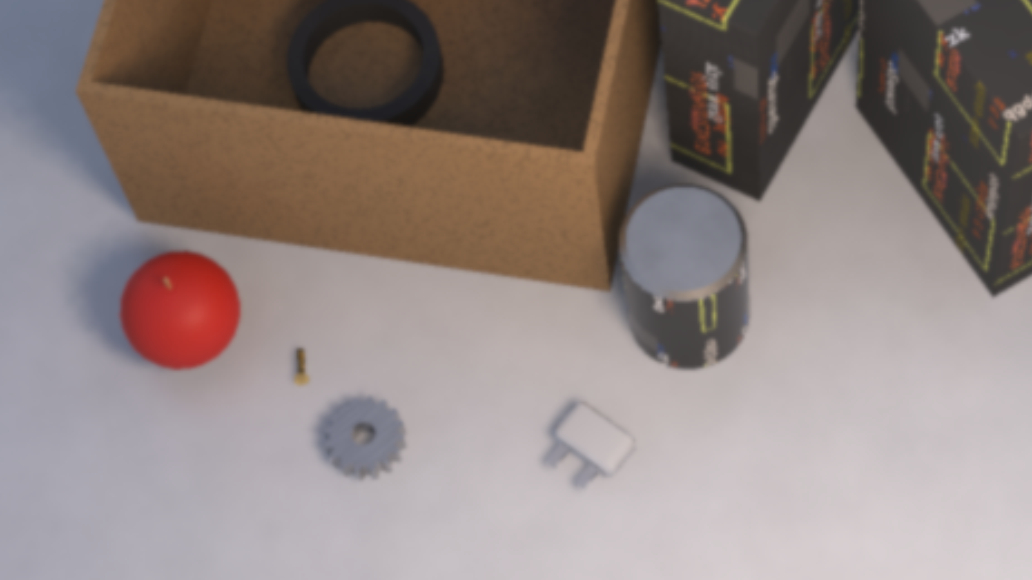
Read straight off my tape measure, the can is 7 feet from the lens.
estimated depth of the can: 7 feet
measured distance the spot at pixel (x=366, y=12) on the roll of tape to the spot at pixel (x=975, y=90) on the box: 2 feet
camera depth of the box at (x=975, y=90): 7 feet
